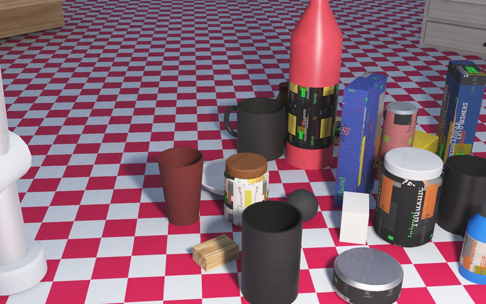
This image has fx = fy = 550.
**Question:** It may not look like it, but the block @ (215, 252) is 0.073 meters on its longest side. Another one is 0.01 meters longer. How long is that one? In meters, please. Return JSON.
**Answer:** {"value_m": 0.083}

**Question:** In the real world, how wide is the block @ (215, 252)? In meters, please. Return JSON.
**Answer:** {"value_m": 0.048}

